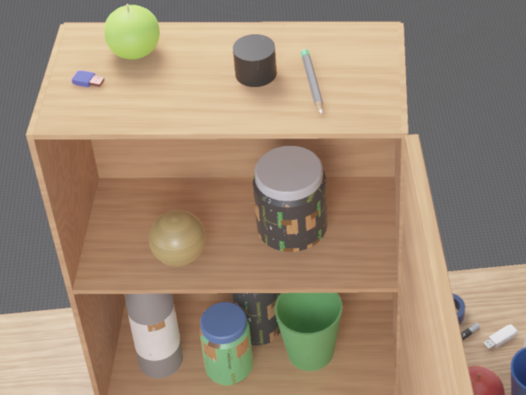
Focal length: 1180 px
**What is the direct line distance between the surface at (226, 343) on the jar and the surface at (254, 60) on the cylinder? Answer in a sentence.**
I'd say 0.45 m.

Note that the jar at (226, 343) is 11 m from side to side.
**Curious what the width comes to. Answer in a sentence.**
I think there's been a mix-up: it looks like 0.06 m, not 11 m.

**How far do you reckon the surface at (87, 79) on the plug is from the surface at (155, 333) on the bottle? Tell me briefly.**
Estimated: 0.41 m.

